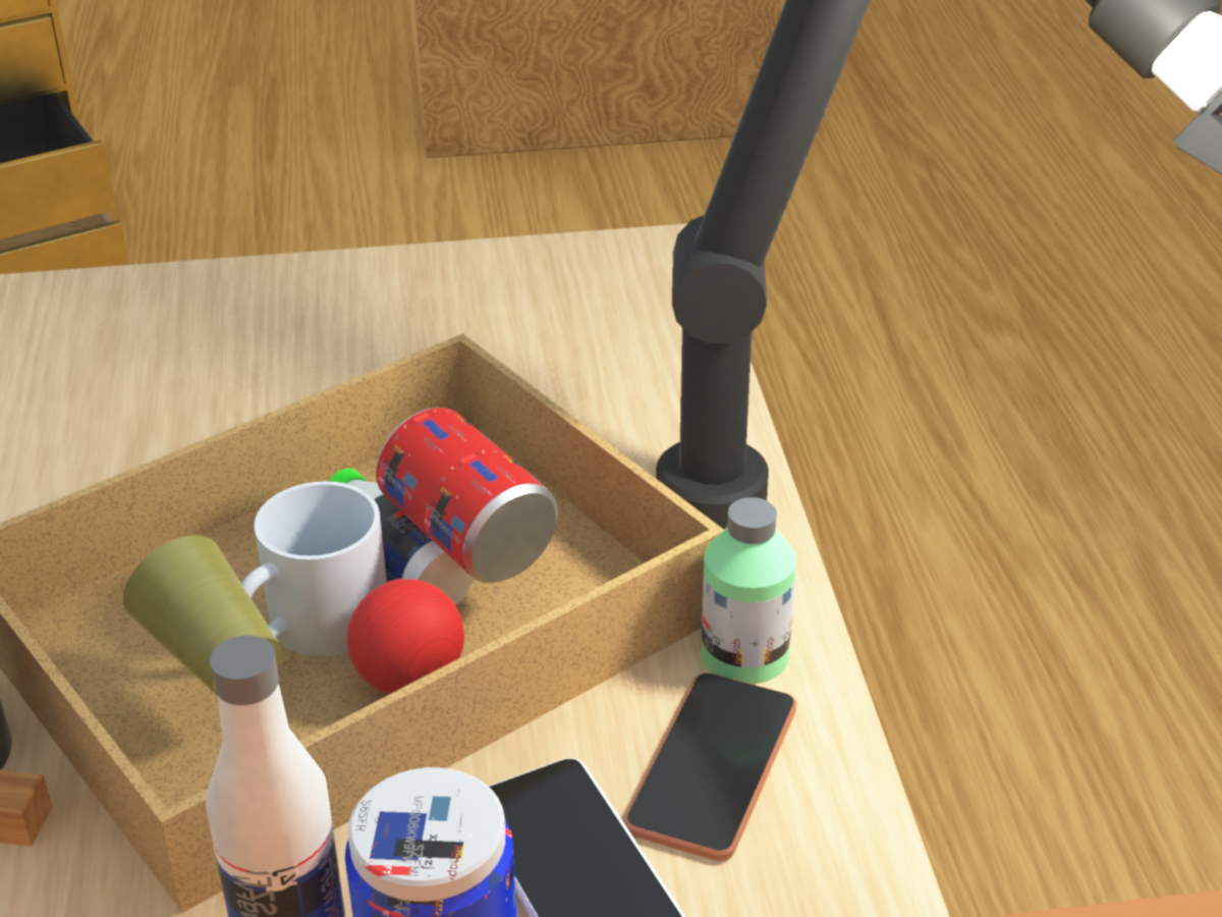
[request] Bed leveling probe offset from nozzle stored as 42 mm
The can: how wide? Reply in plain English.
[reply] Close to 72 mm.
